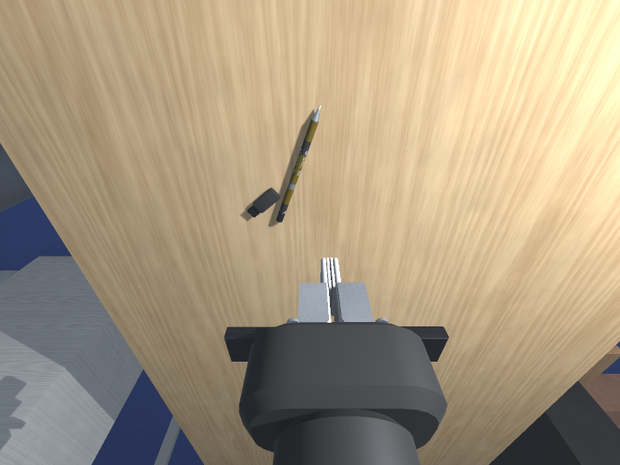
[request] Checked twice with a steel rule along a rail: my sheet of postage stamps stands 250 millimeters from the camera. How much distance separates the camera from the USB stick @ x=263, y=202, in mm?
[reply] 303 millimeters
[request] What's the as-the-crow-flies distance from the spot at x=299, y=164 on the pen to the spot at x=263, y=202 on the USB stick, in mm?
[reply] 62 millimeters
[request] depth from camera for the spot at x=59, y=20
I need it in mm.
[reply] 218 millimeters
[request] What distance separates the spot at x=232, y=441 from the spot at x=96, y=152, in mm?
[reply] 771 millimeters
